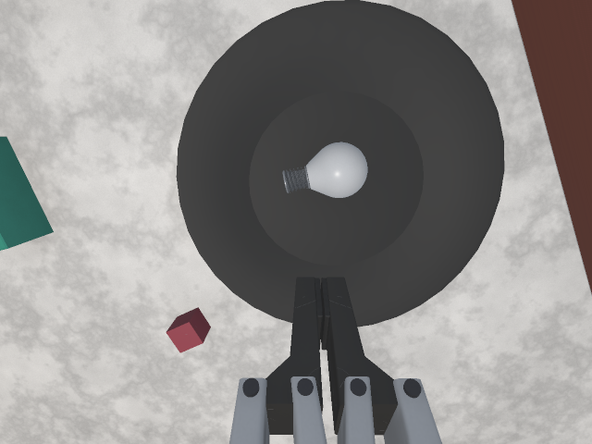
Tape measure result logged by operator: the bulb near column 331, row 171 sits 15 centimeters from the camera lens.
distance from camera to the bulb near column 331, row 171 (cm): 15
